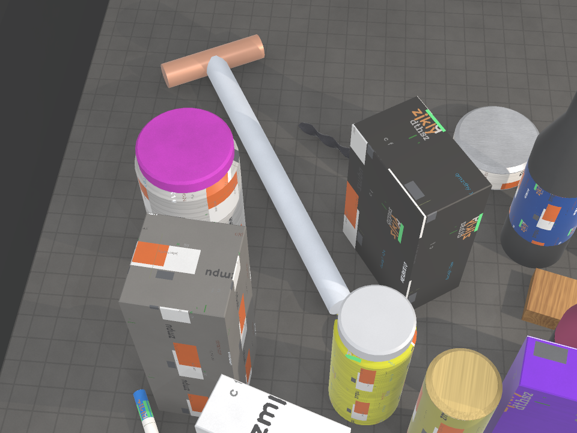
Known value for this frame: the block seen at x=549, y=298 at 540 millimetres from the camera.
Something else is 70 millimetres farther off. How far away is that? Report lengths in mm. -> 610 millimetres.
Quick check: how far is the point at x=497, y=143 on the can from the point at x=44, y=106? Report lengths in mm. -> Approximately 533 millimetres.
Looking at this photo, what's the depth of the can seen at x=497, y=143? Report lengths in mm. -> Approximately 596 millimetres.
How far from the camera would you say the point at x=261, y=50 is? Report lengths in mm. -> Approximately 664 millimetres.
